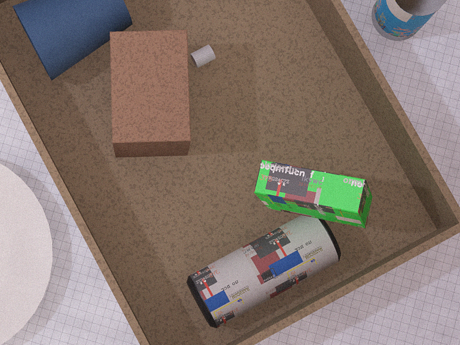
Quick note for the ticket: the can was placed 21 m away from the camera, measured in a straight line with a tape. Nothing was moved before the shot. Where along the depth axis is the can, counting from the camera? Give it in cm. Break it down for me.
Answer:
21 m can't be right, so I'll go by the picture.
True size ≈ 13.5 cm
Edge pixels: (197, 304), (331, 232)
Size in pixels = √((331 - 197)² + (304 - 232)²) = 152 px
Focal length ≈ 1050 px
Depth = focal length × true size / size in pixels = 1050 × 13.5 / 152 = 93.3 cm
